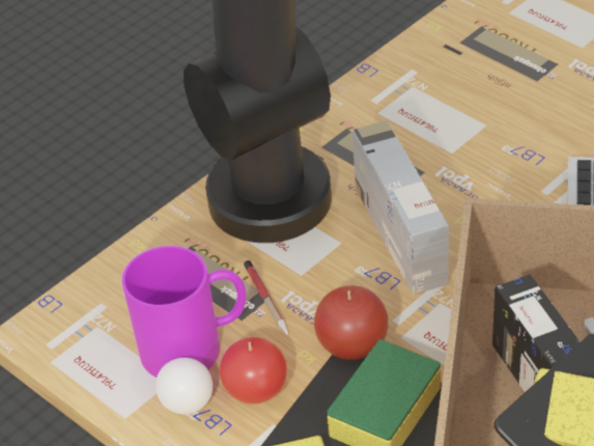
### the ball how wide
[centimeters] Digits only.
6

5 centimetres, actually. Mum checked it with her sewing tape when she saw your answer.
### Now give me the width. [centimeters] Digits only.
5

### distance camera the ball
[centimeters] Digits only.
127

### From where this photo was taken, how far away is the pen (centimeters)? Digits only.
139

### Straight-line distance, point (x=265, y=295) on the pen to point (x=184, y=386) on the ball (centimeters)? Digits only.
16

